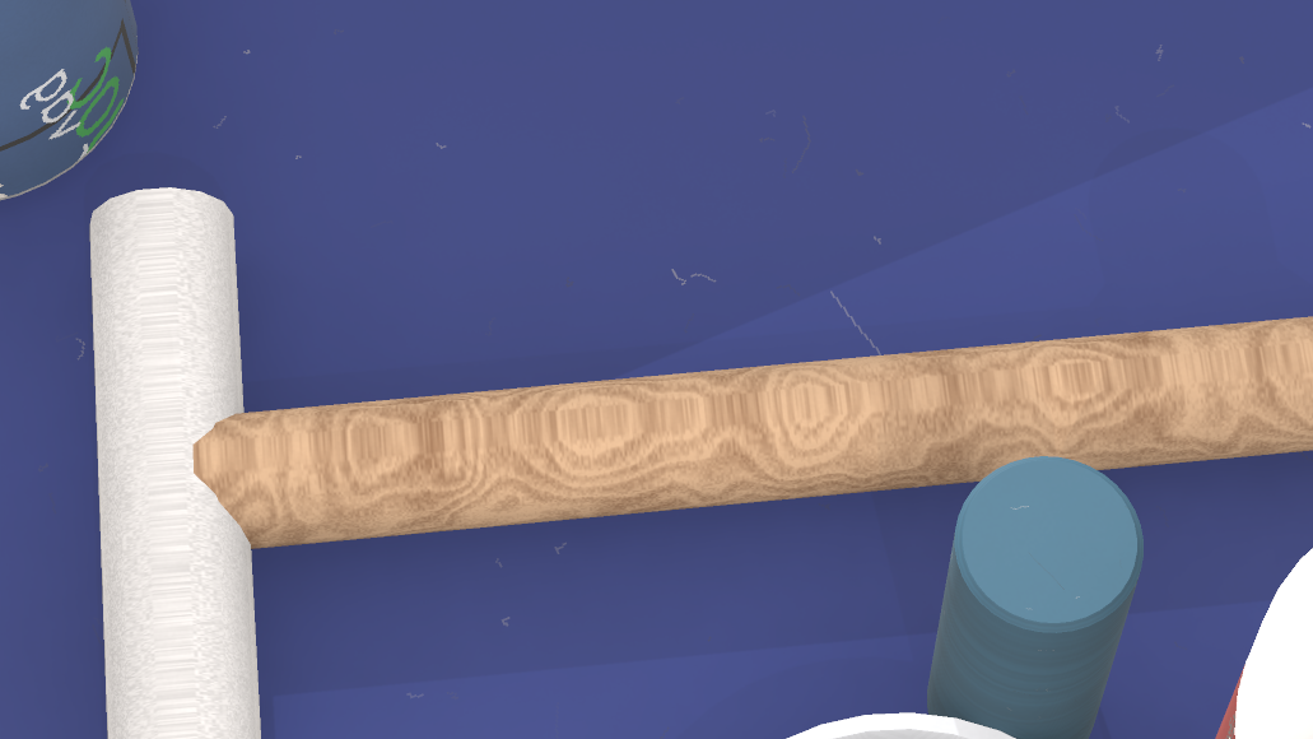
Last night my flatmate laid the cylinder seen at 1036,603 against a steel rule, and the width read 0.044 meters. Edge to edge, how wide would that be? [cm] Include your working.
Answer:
True size ≈ 4.4 cm (your figure)
No estimate is needed, so the answer is 4.4 cm.
